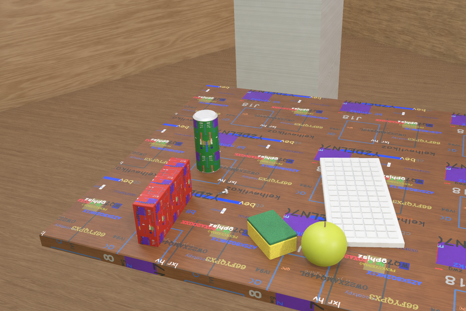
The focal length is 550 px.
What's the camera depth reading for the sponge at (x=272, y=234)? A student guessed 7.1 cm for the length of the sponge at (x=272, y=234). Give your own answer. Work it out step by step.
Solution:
Physical span ≈ 9.2 cm
Opposite edges: (256, 215), (288, 252)
Span in pixels = √((288 - 256)² + (252 - 215)²) = 49 px
Depth = focal length × physical span / span in pixels = 550 × 9.2 / 49 = 103.3 cm
